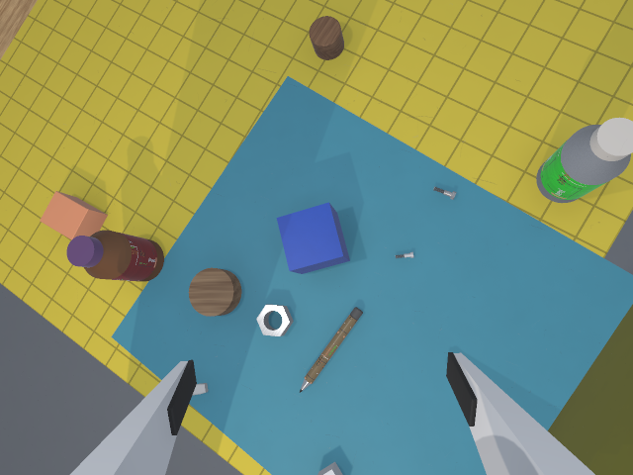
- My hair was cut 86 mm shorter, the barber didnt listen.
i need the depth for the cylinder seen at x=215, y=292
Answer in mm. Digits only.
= 475
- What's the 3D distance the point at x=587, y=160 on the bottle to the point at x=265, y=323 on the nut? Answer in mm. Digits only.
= 335
